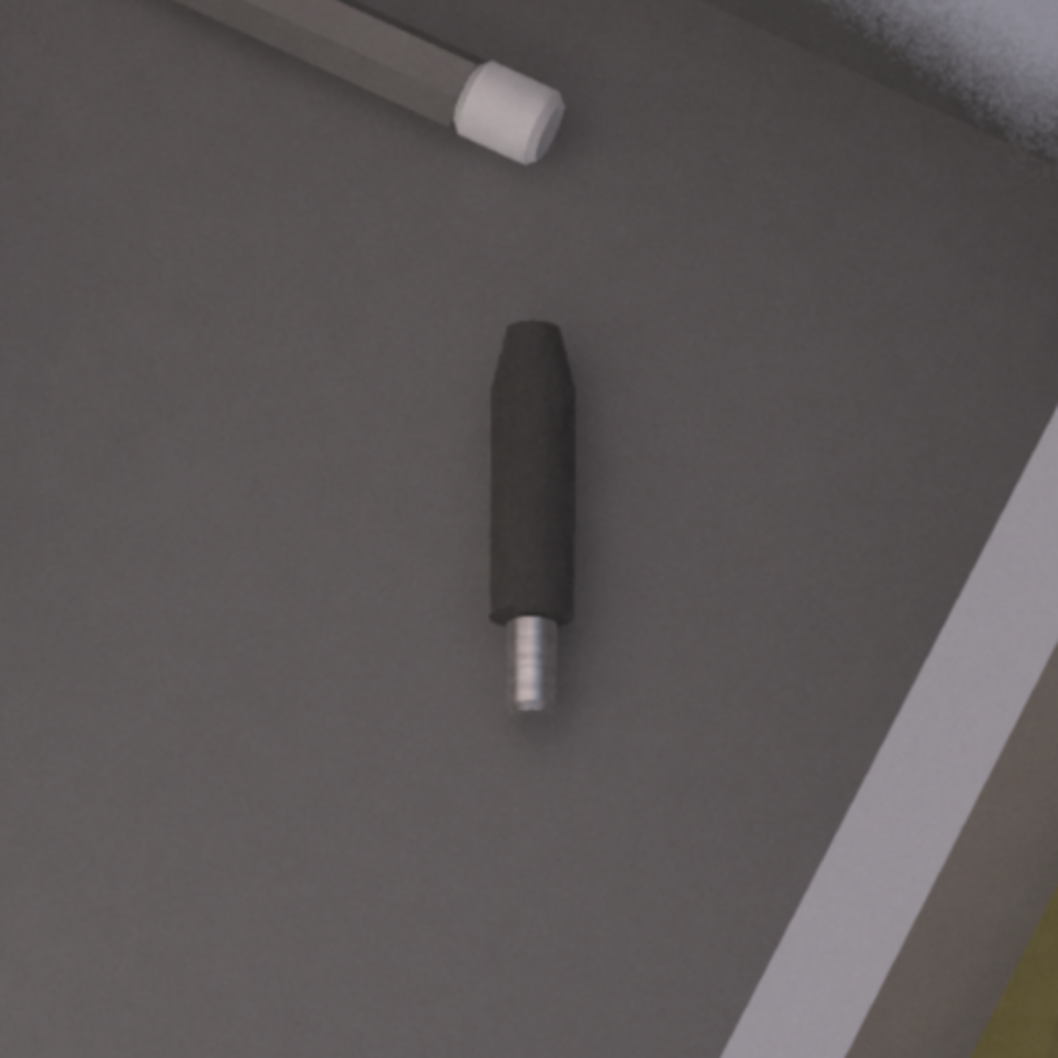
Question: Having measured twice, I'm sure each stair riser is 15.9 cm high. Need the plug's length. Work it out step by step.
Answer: Distance from the camera ≈ 68.9 cm
Edge pixels: (532, 321), (532, 717)
Size in the image = 717 - 321 = 396 px
Focal length ≈ 6350 px
Physical size = distance from the camera × size in the image / focal length = 68.9 × 396 / 6350 = 4.3 cm
